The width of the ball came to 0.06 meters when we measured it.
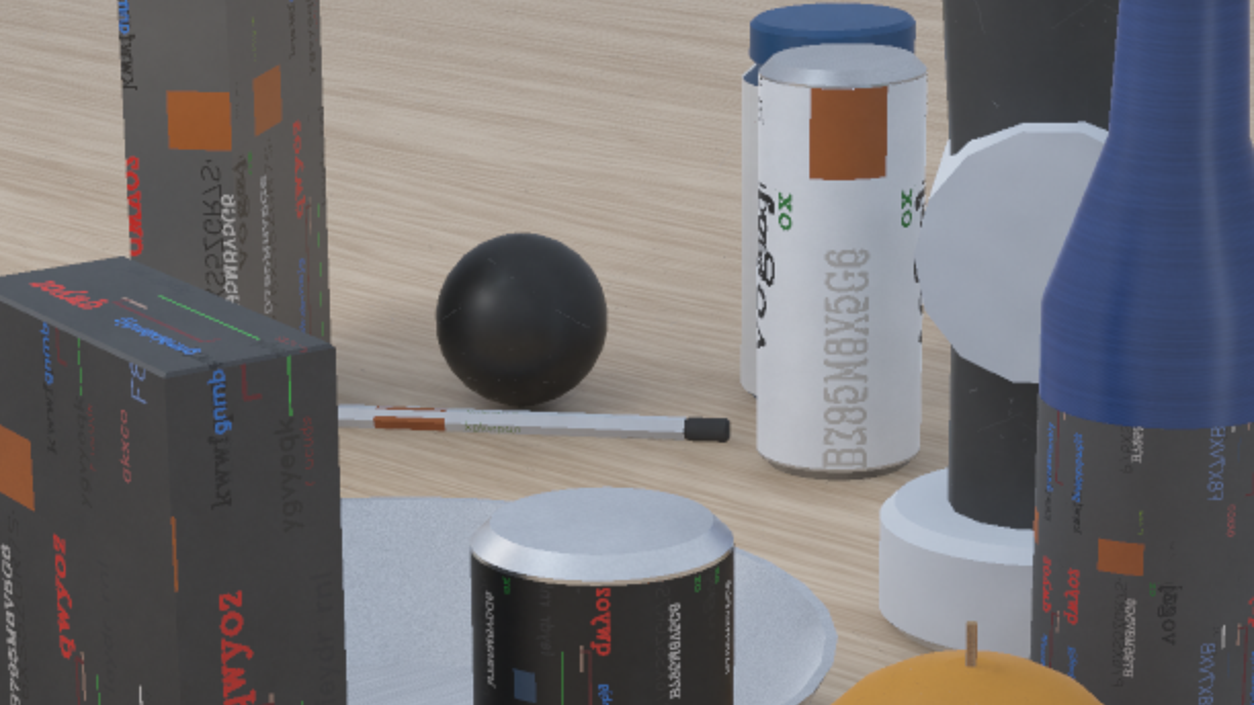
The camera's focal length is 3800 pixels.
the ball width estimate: 0.06 meters.
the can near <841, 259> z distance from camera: 1.24 meters.
